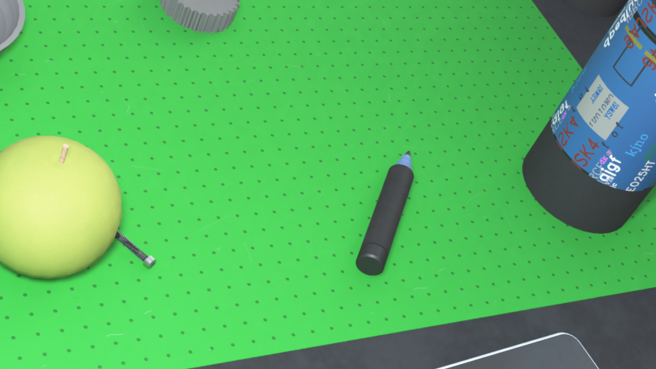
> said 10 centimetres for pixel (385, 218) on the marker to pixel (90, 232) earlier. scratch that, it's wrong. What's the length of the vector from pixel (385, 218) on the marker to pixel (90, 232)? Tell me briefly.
It's about 18 centimetres.
